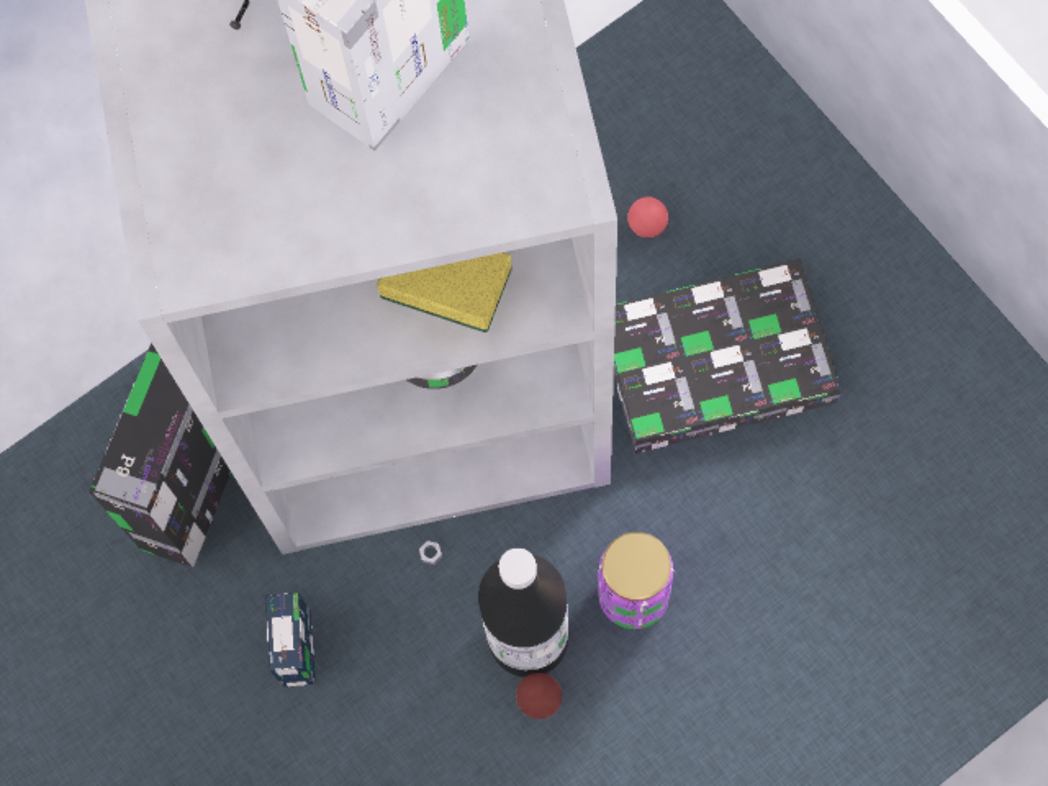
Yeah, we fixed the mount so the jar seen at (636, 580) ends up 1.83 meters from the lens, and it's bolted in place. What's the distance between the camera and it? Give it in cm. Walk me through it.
Distance = 183.0 cm, as given
So the depth is 183.0 cm.
